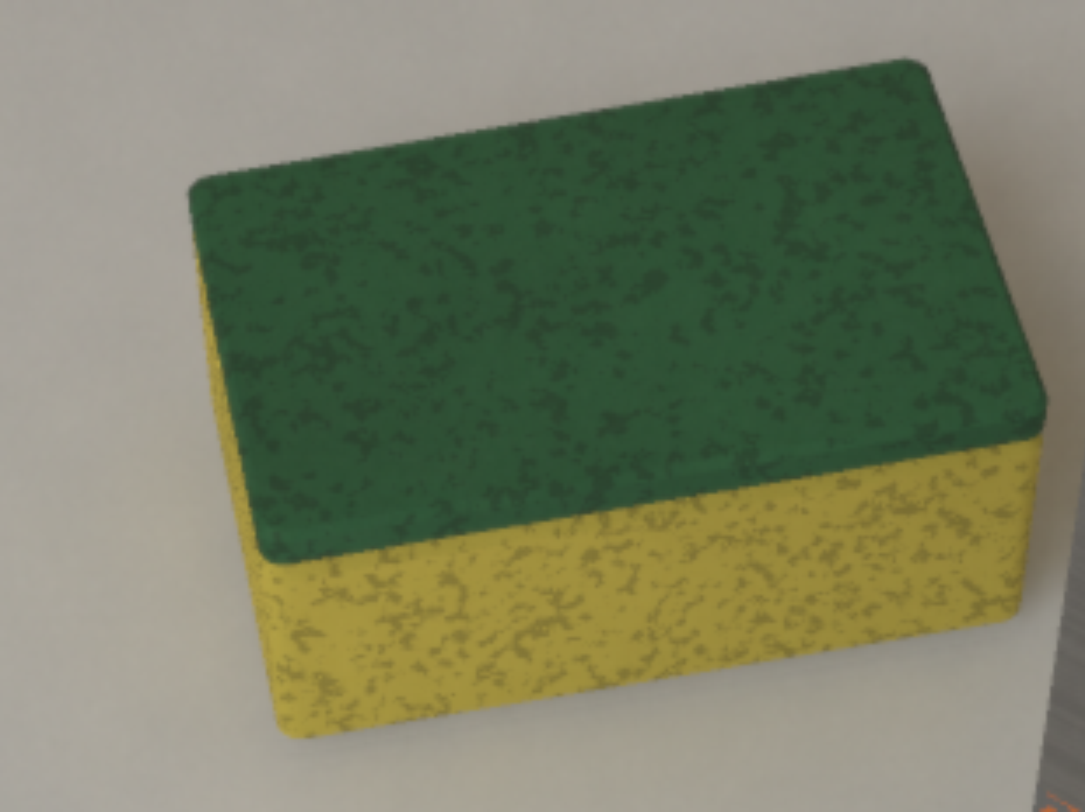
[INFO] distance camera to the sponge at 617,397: 47.5 centimetres
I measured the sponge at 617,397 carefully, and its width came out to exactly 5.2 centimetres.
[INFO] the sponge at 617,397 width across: 5.2 centimetres
